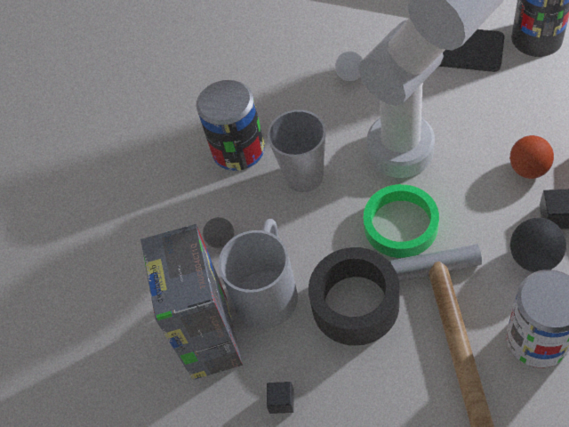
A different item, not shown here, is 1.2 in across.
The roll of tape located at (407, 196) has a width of 3.7 in.
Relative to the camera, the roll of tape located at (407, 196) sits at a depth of 41.1 in.
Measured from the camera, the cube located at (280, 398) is 35.2 in away.
